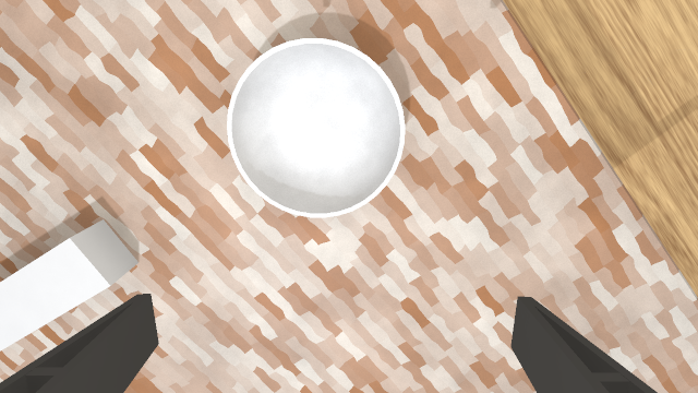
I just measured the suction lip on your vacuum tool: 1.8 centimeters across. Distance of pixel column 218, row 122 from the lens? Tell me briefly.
Around 27.2 centimeters.
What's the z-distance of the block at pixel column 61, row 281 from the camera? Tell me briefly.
Roughly 27.4 centimeters from the viewpoint.
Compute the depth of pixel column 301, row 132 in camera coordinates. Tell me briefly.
I'd say 26.8 centimeters.
